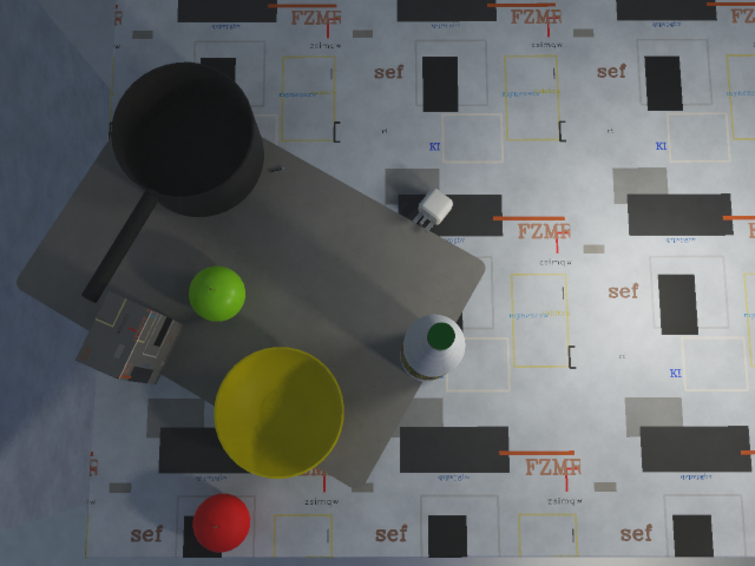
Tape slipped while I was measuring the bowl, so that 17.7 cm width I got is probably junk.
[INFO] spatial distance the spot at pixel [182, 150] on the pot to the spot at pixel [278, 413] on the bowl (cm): 42.8
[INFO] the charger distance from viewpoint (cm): 115.6
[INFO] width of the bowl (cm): 18
